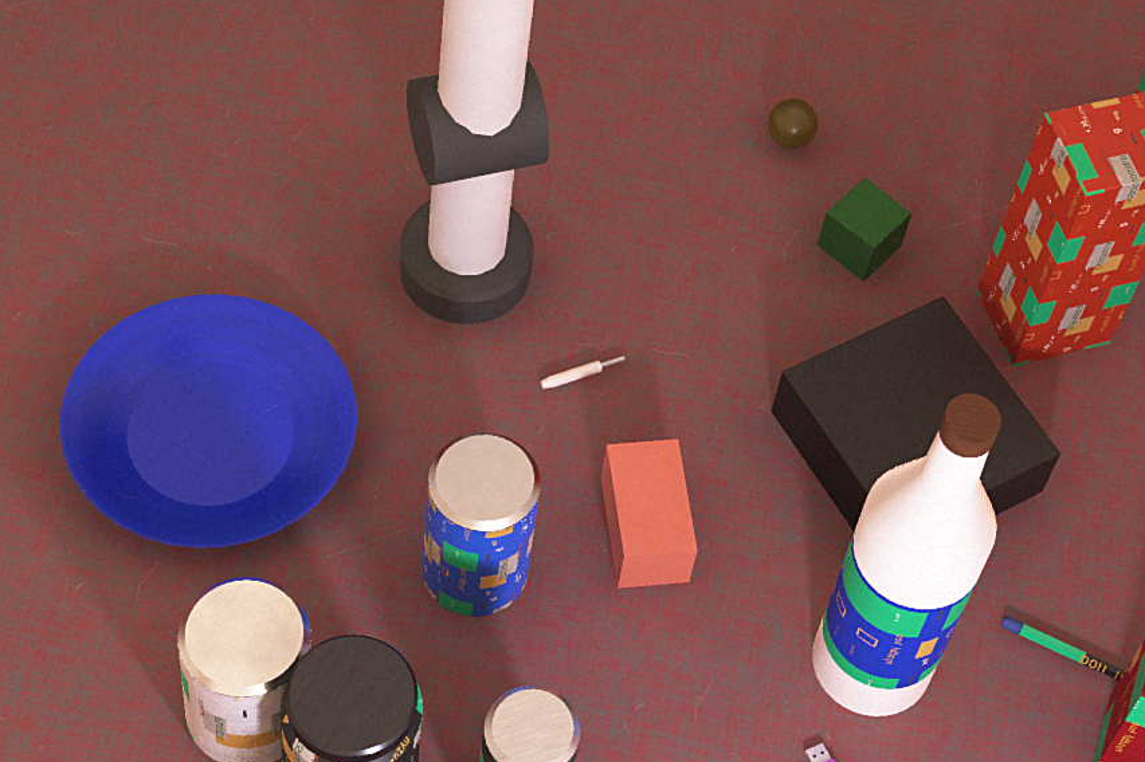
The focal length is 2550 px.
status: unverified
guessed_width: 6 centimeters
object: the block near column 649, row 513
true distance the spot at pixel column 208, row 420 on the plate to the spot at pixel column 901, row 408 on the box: 44 centimeters
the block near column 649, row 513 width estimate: 5 centimeters
